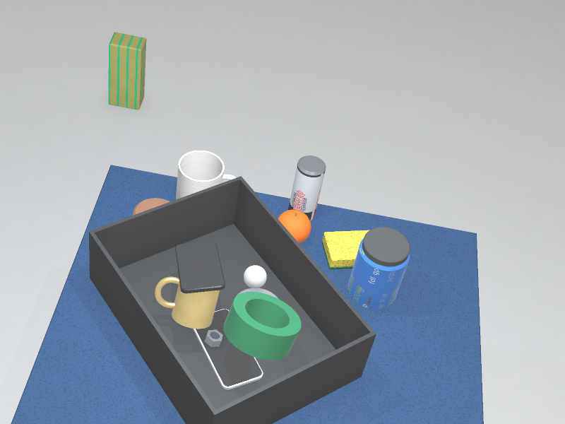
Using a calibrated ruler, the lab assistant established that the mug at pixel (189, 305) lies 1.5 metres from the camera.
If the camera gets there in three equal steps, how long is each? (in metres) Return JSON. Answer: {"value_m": 0.5}
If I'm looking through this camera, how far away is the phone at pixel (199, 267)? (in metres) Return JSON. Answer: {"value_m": 1.51}
